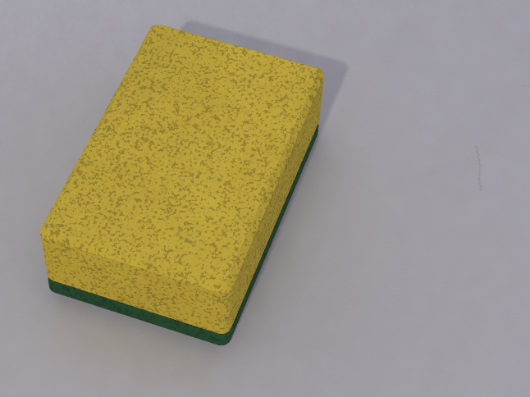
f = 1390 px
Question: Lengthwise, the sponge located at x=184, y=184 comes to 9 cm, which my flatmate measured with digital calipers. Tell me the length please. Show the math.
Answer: True span ~ 9.0 cm (given)
Answer: 9.0 cm
